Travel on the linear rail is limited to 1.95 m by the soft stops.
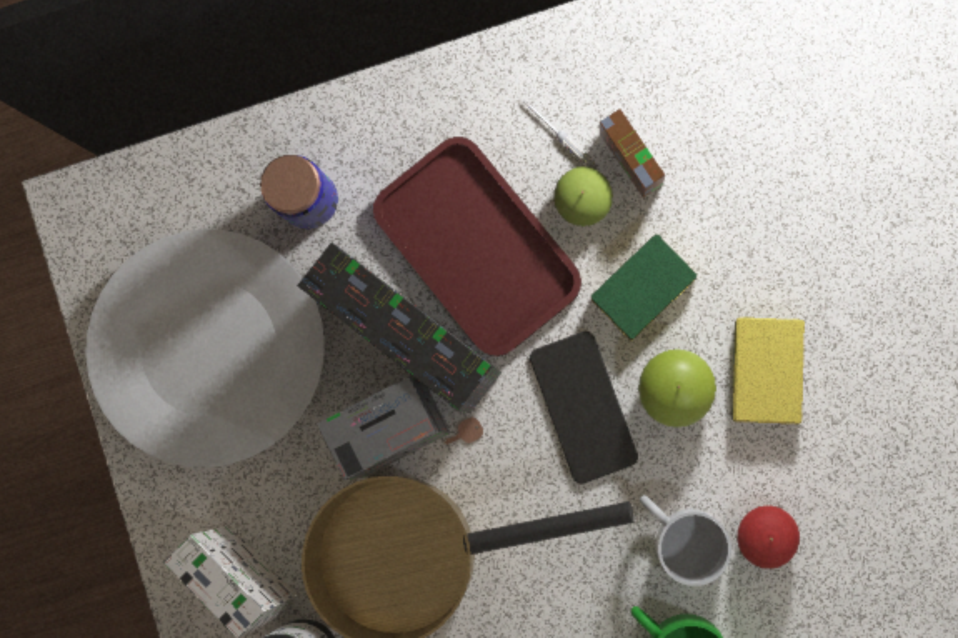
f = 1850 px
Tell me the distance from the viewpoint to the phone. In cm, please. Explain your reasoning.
Actual size ≈ 7.0 cm
Edges: (552, 418), (615, 395)
Apparent size = √((615 − 552)² + (418 − 395)²) = 67 px
Distance from the camera = focal length × actual size ÷ apparent size = 1850 × 7.0 ÷ 67 = 193.3 cm
